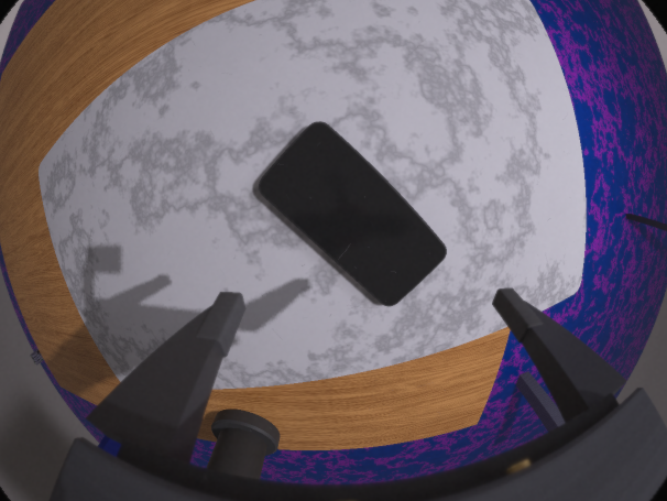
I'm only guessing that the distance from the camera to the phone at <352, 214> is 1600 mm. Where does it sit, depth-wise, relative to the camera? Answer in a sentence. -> I'd estimate 173 mm.
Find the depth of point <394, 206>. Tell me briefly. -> Roughly 172 mm.
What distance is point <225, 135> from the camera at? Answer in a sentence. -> The camera is 165 mm from point <225, 135>.
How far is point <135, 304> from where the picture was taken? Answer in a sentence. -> That's 207 mm.
